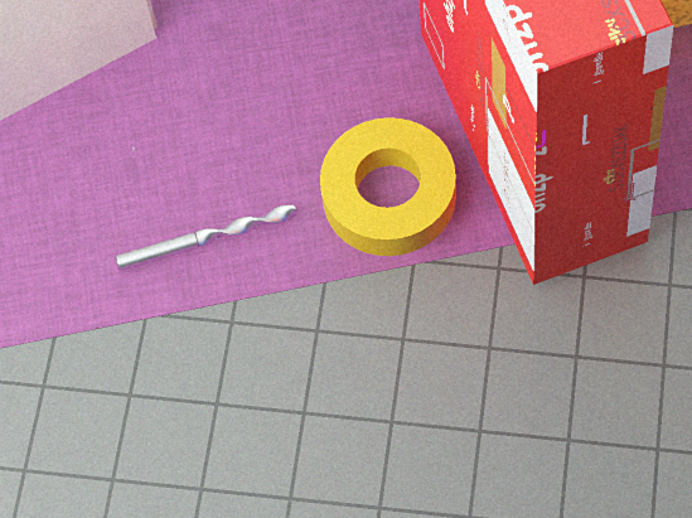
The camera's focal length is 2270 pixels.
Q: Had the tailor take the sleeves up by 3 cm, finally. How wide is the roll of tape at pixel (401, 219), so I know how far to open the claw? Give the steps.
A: Distance from the camera ~ 109.4 cm
Opposite edges: (320, 186), (455, 186)
Size in pixels = 455 - 320 = 135 px
Physical size = distance from the camera * size in pixels / focal length = 109.4 * 135 / 2270 = 6.5 cm
